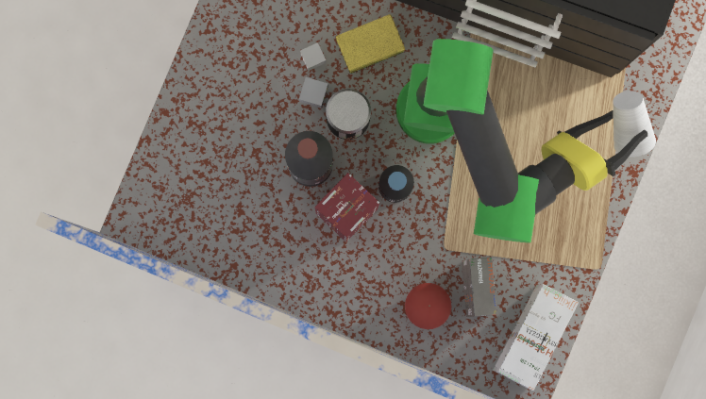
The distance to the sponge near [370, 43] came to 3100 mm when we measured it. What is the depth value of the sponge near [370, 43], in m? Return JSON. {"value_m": 3.1}
